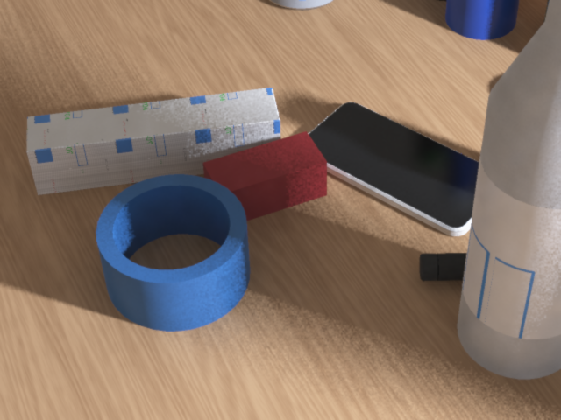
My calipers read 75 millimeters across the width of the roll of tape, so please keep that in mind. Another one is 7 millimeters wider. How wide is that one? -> 82 millimeters
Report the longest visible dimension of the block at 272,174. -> around 57 millimeters
